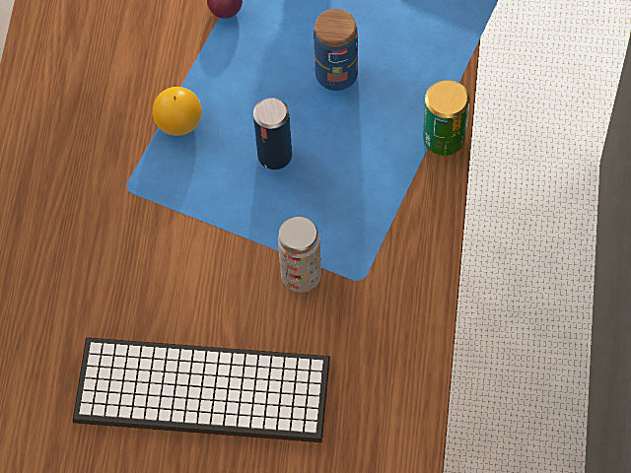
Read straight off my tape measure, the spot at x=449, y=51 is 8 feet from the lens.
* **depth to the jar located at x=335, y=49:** 8 feet.
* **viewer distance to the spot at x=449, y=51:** 8 feet.
